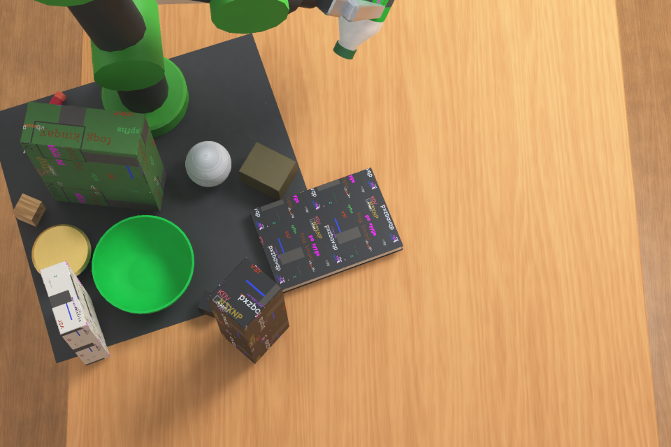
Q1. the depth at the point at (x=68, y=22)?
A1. 300 centimetres

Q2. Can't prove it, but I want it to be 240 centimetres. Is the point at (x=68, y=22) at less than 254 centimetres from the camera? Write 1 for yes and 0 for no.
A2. 0

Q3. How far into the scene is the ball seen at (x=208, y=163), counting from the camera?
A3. 198 centimetres

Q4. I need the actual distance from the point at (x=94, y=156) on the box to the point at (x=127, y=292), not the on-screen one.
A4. 24 centimetres

